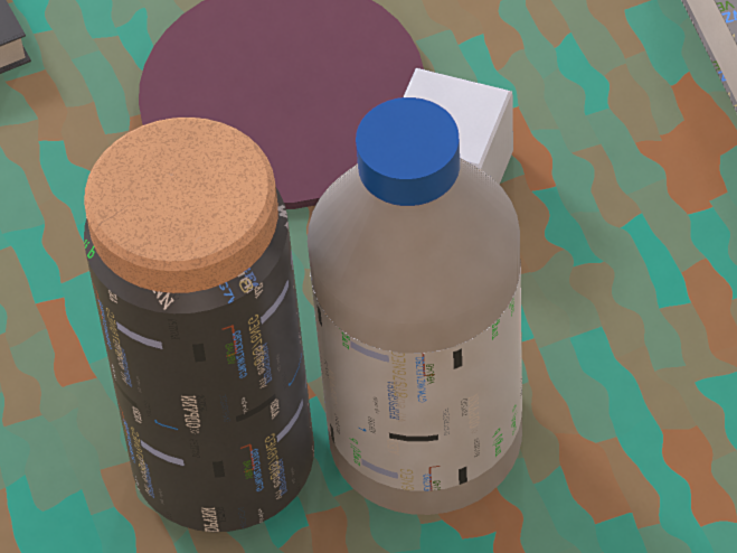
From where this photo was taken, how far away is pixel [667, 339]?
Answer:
1018 mm
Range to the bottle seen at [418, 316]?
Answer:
892 mm
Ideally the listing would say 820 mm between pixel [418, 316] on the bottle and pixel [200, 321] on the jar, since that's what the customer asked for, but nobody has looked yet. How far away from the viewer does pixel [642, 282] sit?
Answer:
1031 mm
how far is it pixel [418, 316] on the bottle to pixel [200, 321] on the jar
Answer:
65 mm
